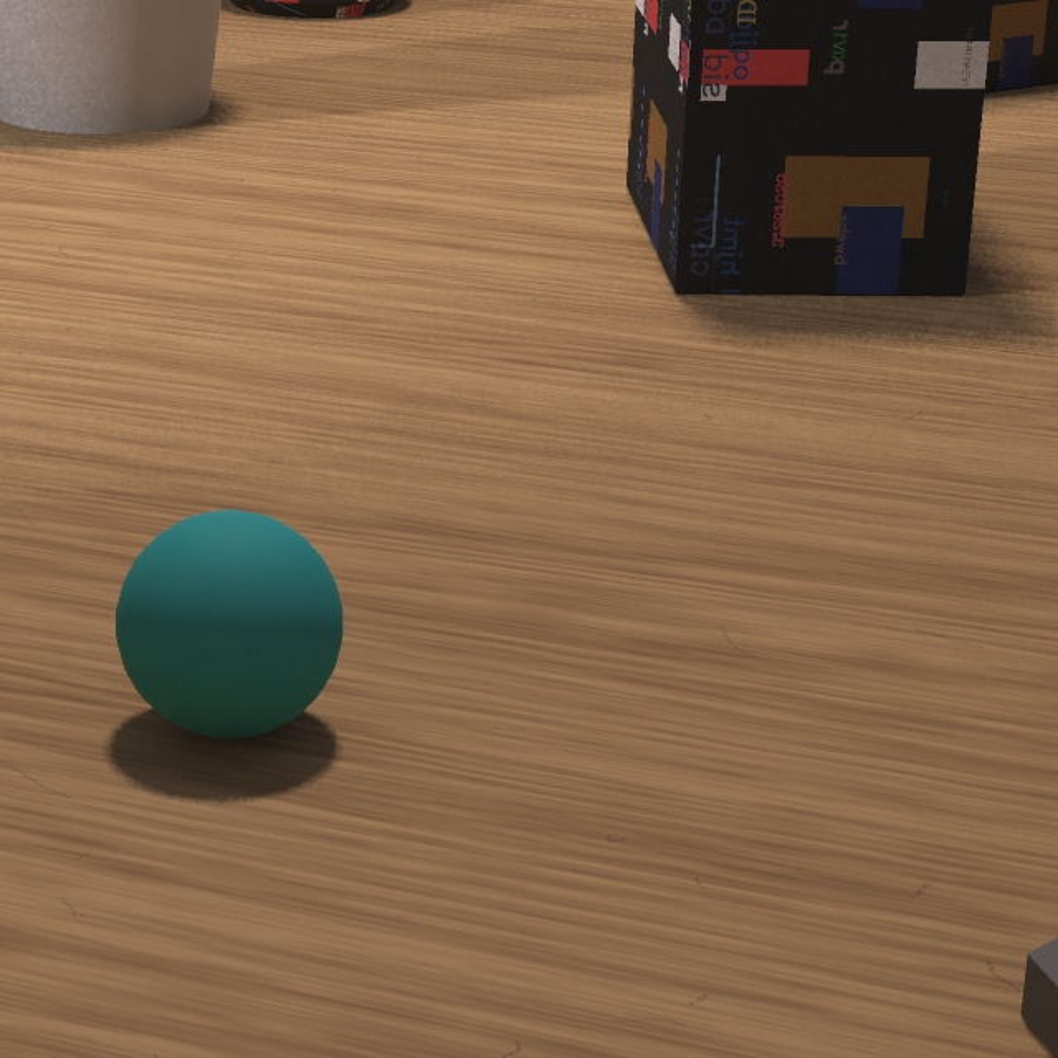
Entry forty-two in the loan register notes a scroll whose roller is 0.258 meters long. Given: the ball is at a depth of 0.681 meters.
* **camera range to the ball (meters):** 0.681
